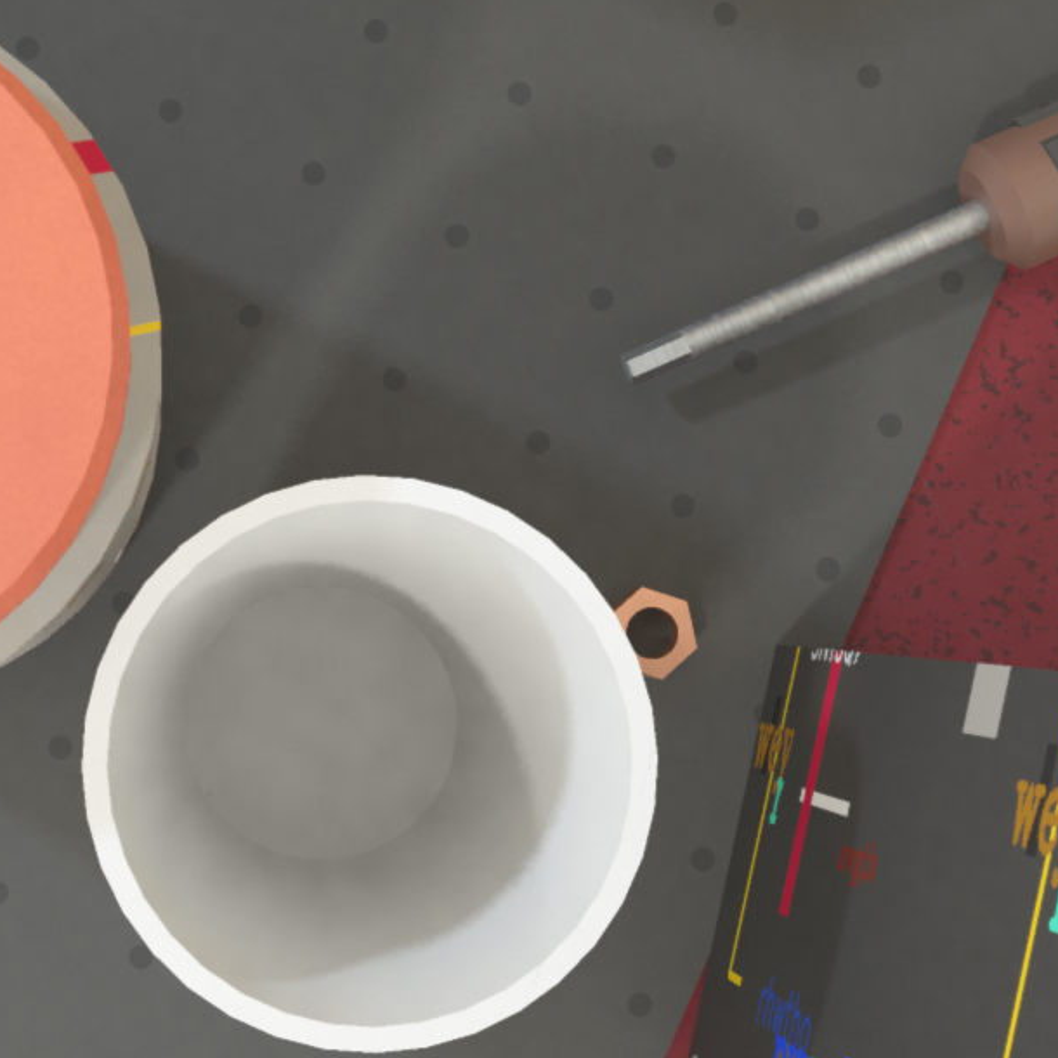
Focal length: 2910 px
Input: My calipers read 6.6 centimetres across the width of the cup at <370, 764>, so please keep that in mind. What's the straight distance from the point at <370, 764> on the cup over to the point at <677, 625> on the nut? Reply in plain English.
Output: Straight-line distance, the point at <370, 764> on the cup to the point at <677, 625> on the nut: 5 centimetres.
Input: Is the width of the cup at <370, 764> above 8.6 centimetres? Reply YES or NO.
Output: NO
